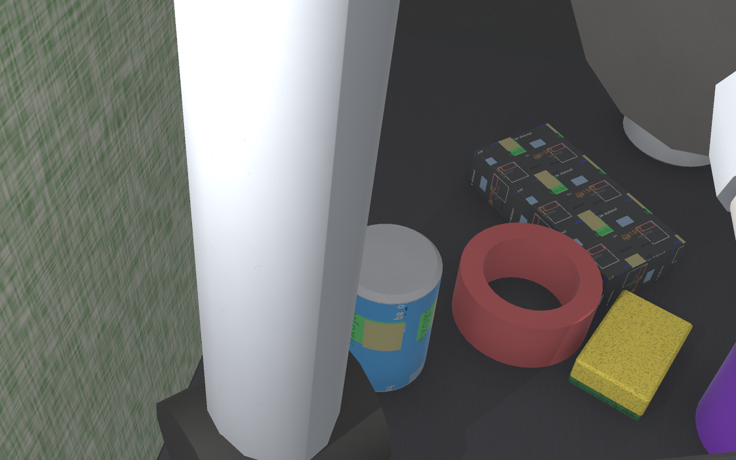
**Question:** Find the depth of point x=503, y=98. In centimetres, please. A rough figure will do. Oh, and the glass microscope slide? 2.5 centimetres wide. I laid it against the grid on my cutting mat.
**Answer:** Its depth is about 90 centimetres.

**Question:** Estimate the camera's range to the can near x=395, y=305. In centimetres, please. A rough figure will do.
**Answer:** 55 centimetres, roughly.

